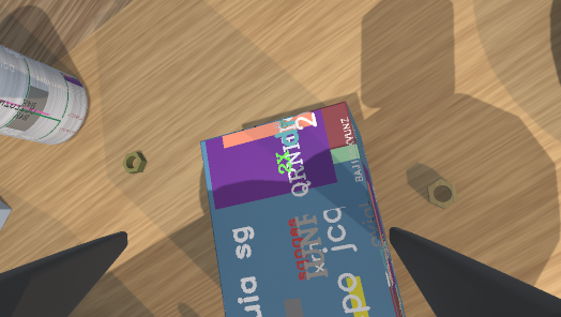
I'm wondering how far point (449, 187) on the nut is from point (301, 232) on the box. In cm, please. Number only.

9

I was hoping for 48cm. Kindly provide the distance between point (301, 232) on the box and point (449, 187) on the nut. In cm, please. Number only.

9

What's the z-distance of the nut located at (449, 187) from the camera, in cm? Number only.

19.6

